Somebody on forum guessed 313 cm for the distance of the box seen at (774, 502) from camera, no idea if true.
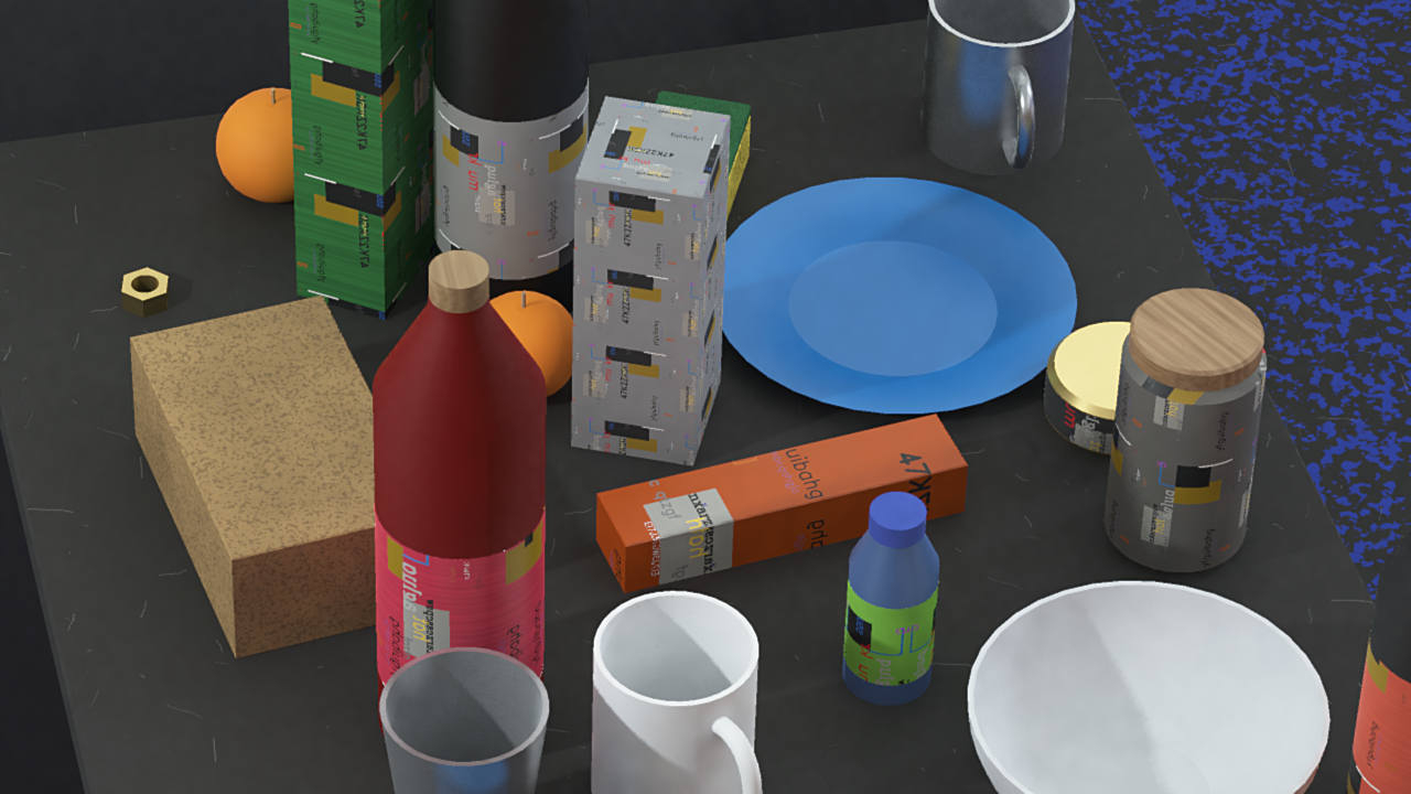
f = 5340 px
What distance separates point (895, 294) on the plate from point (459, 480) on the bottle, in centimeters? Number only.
51
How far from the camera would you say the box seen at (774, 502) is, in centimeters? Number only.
294
